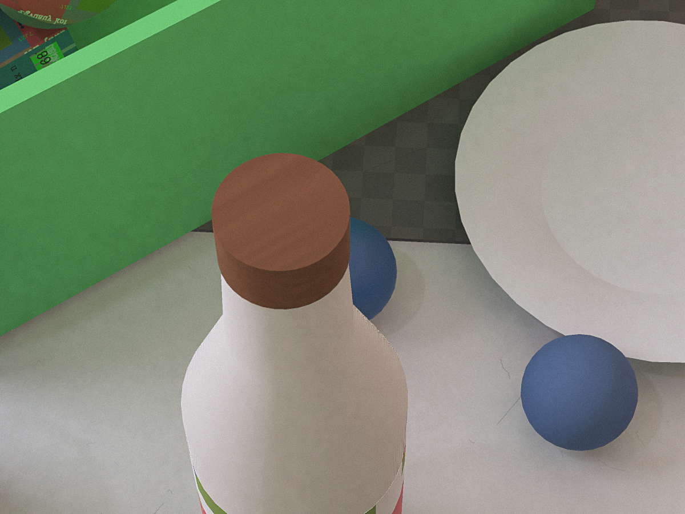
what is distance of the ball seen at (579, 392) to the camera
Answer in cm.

about 55.1 centimeters

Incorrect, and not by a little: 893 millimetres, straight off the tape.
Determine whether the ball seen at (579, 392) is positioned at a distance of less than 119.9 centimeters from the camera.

yes

